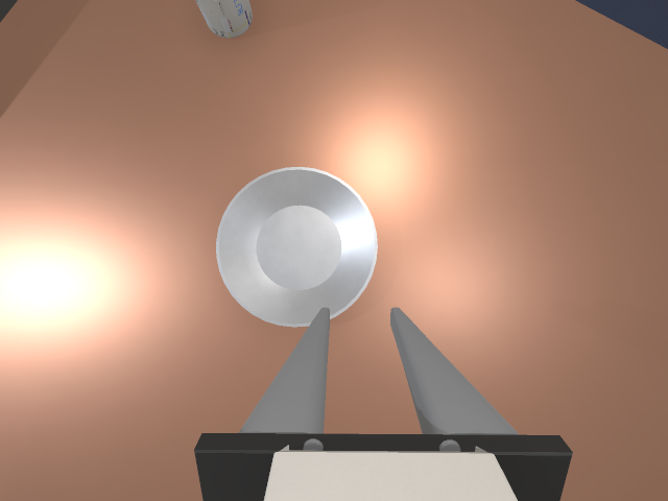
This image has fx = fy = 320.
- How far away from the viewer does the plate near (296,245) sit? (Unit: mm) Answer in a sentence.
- The depth is 338 mm.
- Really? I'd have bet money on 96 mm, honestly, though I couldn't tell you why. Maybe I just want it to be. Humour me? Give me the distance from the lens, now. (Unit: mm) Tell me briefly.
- Depth: 338 mm.
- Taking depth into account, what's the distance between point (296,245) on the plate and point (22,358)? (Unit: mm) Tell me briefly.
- ~302 mm
